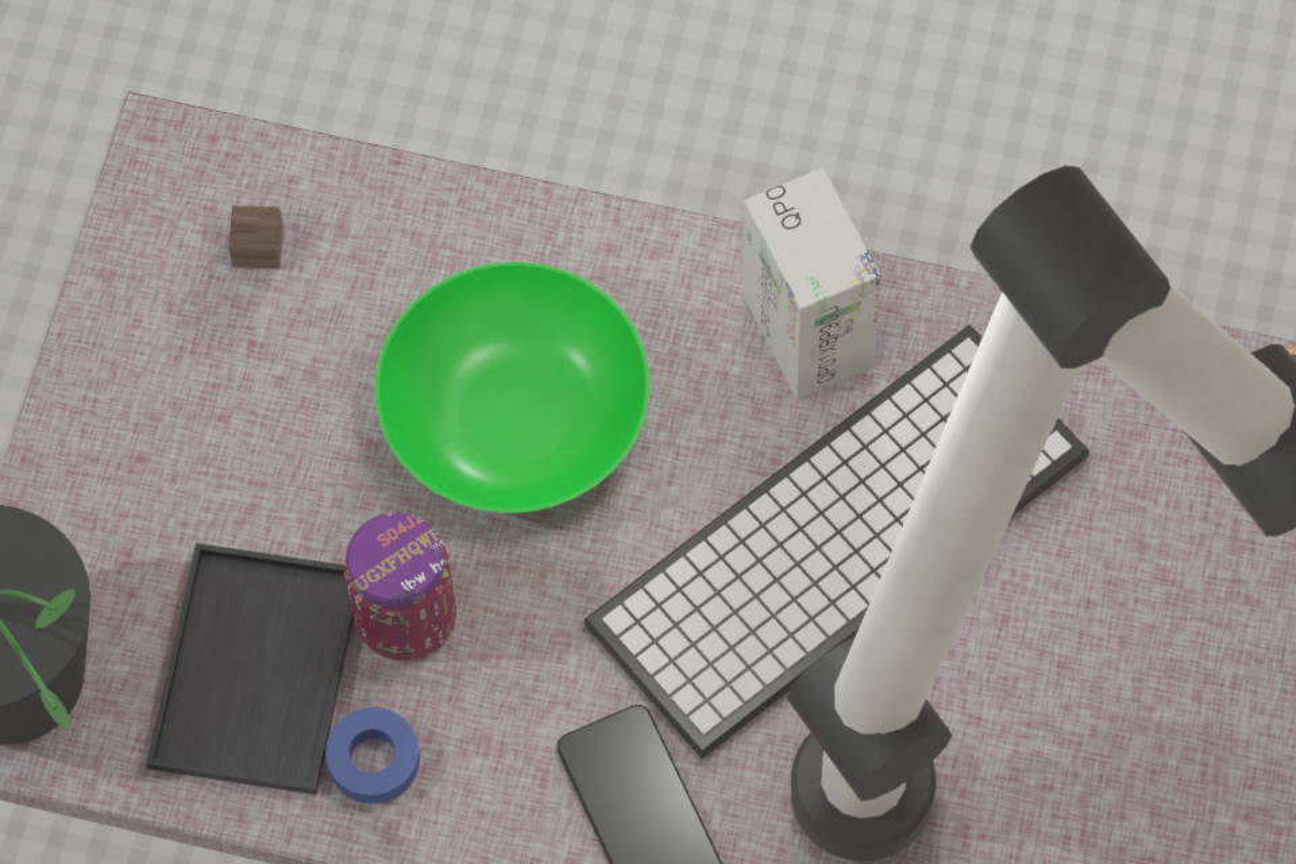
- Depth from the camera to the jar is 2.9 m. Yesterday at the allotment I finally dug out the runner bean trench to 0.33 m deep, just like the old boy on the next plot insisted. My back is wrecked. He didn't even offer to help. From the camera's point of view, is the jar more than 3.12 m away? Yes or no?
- No.
